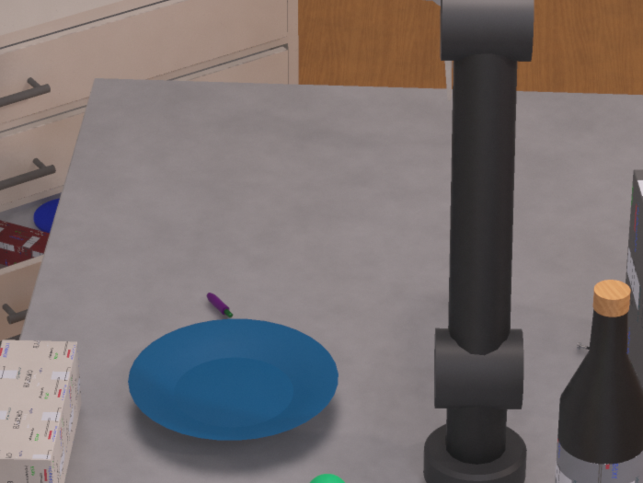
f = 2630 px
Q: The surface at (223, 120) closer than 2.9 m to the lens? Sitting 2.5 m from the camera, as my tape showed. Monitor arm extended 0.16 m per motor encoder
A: Yep
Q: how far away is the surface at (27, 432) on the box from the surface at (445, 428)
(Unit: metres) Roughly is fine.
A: Approx. 0.3 m
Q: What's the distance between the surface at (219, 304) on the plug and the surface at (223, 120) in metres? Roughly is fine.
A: Approx. 0.3 m
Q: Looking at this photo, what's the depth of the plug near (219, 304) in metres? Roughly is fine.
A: Approx. 2.2 m
